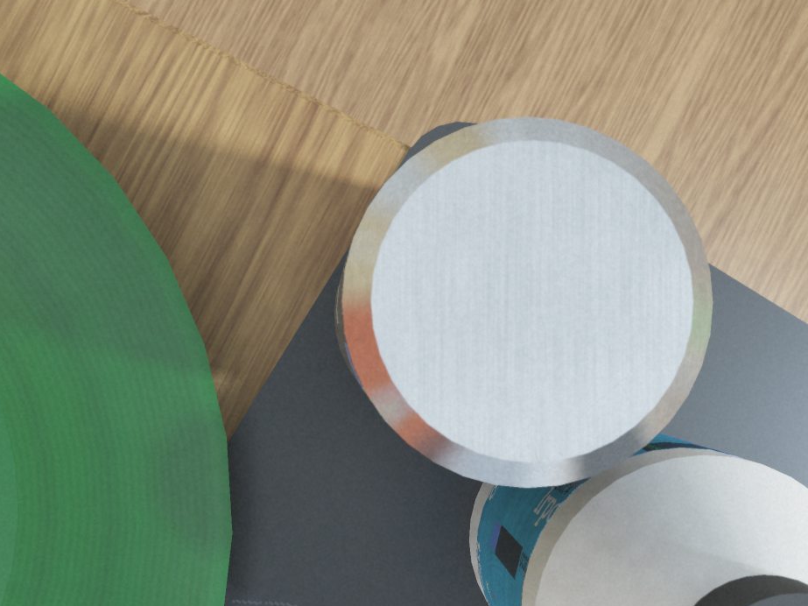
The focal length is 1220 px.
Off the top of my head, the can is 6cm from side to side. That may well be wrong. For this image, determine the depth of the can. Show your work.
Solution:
True size ≈ 5.2 cm
Edges: (396, 171), (657, 433)
Size in the image = sqrt((657 - 396)^2 + (433 - 171)^2) = 370 px
Depth = focal length * true size / size in the image = 1220 * 5.2 / 370 = 17.1 cm
